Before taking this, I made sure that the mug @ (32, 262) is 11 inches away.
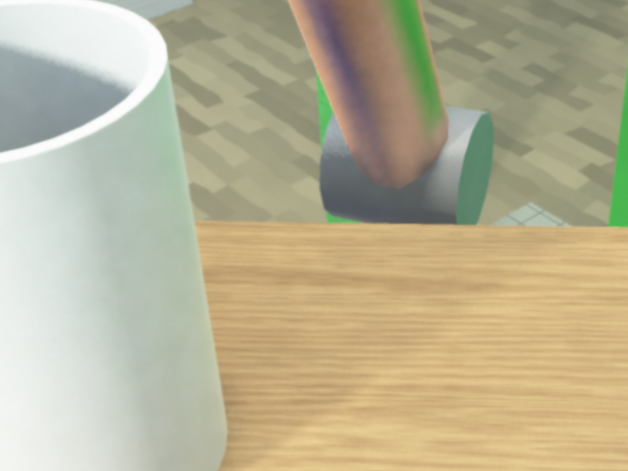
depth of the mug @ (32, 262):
11 inches
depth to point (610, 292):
17 inches
